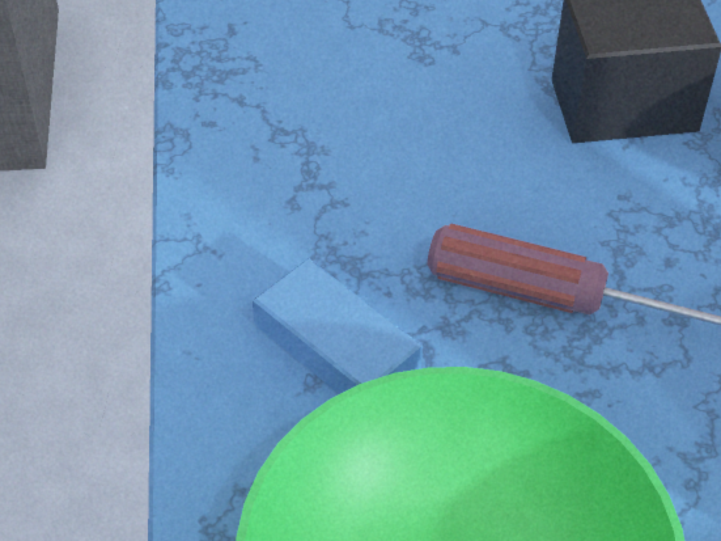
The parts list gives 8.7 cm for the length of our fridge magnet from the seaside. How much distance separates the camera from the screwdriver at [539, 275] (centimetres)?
approximately 55.2 cm
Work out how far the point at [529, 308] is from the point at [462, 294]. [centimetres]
approximately 2.8 cm
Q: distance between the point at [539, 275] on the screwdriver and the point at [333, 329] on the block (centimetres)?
approximately 8.5 cm
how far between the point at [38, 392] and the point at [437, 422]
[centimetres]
approximately 126.1 cm
